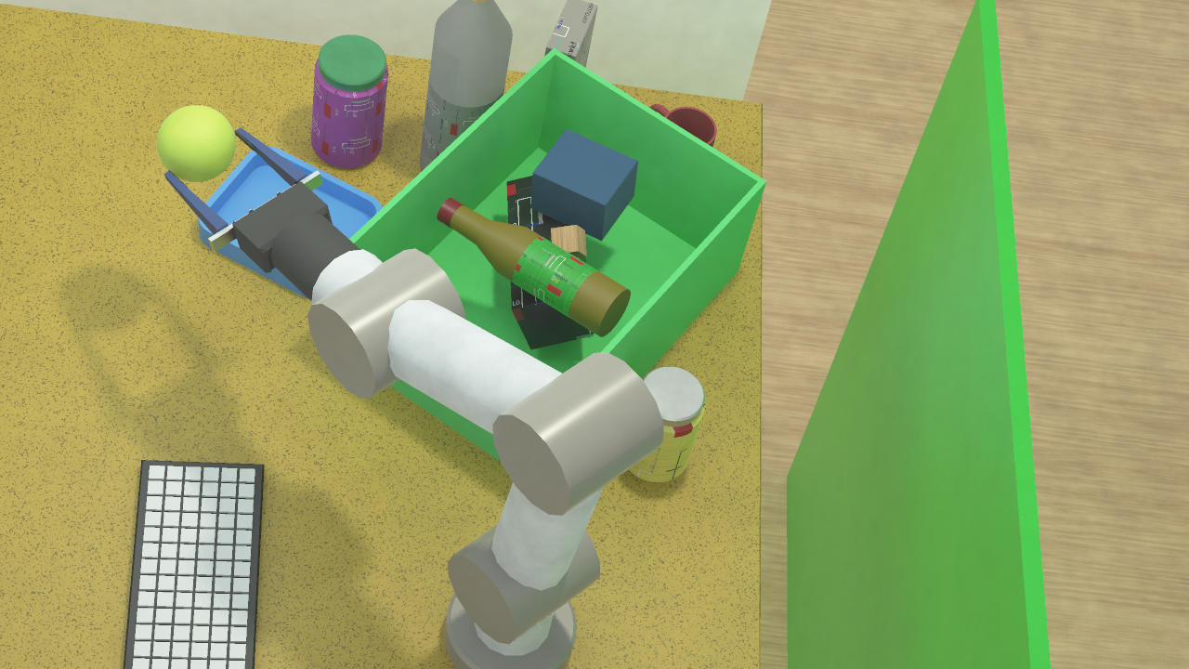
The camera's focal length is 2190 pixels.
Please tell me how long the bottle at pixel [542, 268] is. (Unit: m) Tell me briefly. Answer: The overall length of the bottle at pixel [542, 268] works out to 0.24 m.
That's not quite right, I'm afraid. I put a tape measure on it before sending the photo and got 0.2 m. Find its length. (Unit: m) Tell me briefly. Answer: The true length of the bottle at pixel [542, 268], not its pixel size, is 0.2 m.
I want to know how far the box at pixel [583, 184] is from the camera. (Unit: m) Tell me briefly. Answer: The depth of the box at pixel [583, 184] is 2.06 m.
